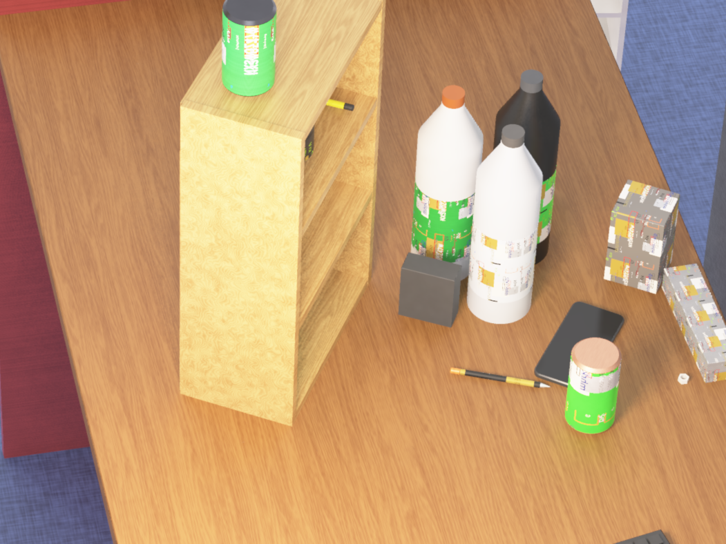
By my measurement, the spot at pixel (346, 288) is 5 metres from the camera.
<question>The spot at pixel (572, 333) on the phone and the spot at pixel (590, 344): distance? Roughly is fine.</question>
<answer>It comes to 0.2 metres.</answer>
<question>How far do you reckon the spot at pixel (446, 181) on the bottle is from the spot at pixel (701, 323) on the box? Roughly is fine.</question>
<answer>I get 0.4 metres.</answer>
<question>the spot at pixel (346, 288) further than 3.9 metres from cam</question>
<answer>yes</answer>
